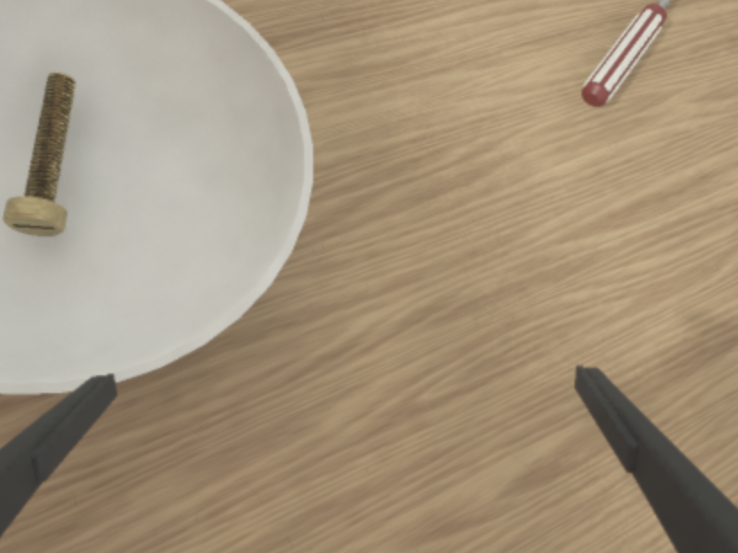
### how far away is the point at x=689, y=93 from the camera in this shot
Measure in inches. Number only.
12.8

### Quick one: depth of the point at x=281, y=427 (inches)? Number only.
8.9

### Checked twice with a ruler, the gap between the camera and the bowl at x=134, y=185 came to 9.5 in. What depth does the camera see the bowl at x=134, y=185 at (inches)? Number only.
9.5

